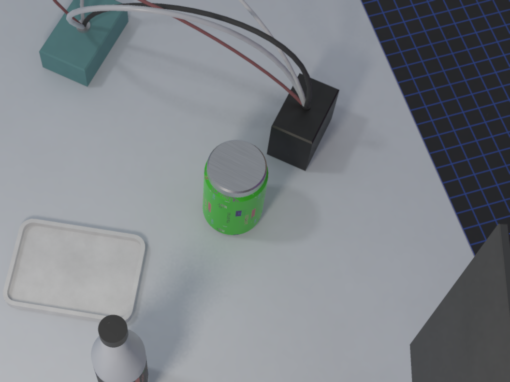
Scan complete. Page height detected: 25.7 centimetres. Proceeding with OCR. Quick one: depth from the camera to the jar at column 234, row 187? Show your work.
Actual size ≈ 7.6 cm
Edges: (203, 185), (266, 189)
Apparent size = √((266 − 203)² + (189 − 185)²) = 63 px
Focal length ≈ 990 px
Depth = focal length × actual size ÷ apparent size = 990 × 7.6 ÷ 63 = 119.4 cm
